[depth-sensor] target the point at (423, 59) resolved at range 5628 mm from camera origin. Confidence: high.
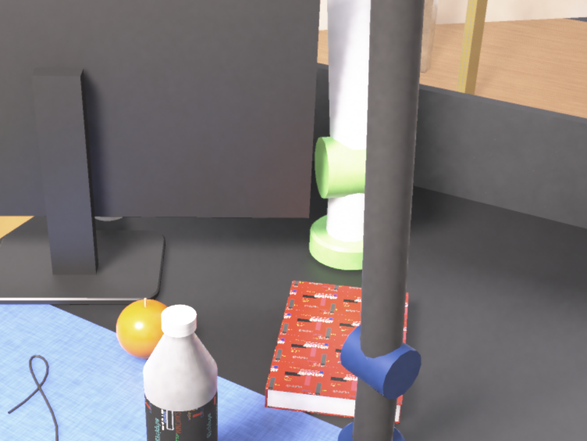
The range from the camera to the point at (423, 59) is 5628 mm.
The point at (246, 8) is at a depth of 1437 mm.
